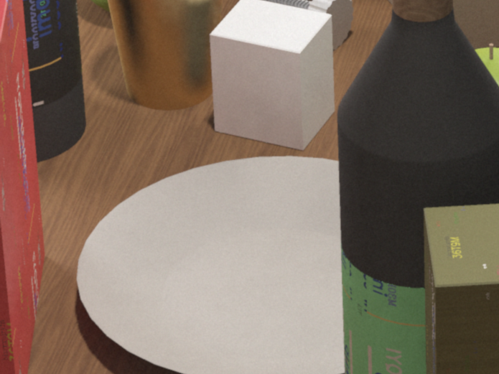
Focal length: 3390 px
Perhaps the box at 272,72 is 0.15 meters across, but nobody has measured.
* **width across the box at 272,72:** 0.08 meters
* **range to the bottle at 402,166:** 1.68 meters
